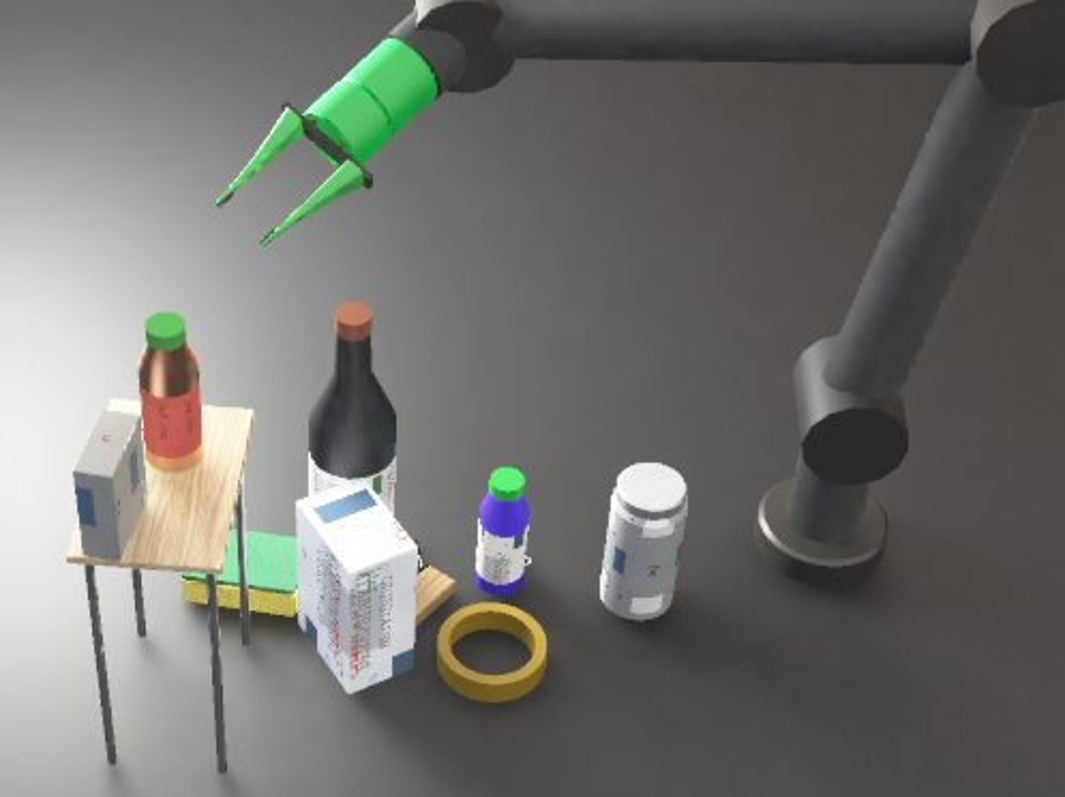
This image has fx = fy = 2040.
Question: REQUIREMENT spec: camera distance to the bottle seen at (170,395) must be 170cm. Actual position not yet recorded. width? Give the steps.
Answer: Distance from the camera: about 154.4 cm
Endpoints: (139, 394), (197, 390)
Size in the image = sqrt((197 - 139)^2 + (394 - 390)^2) = 58 px
True size = distance from the camera * size in the image / focal length = 154.4 * 58 / 2040 = 4.4 cm
